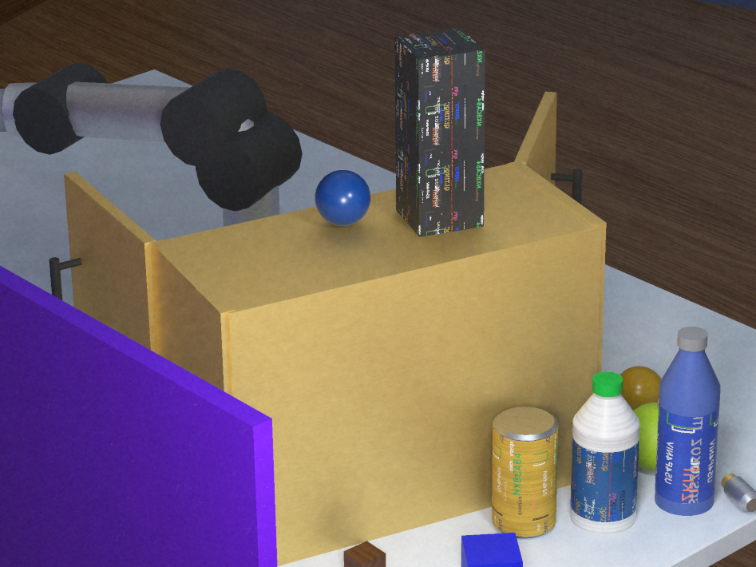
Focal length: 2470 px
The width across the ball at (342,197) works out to 6 cm.
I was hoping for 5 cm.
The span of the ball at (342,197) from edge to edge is 6 cm.
